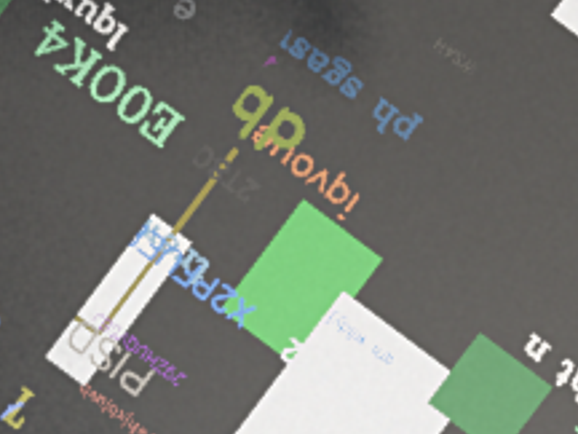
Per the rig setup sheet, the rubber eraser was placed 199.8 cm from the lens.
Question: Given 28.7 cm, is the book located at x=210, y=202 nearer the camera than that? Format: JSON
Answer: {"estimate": true}

